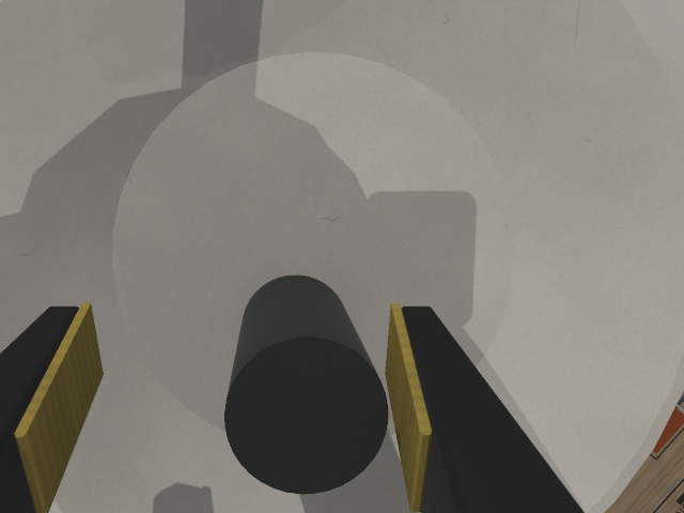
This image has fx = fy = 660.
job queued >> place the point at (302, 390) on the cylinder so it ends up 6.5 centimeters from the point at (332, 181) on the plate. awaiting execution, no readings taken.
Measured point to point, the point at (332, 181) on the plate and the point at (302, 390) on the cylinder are 6.7 centimeters apart.
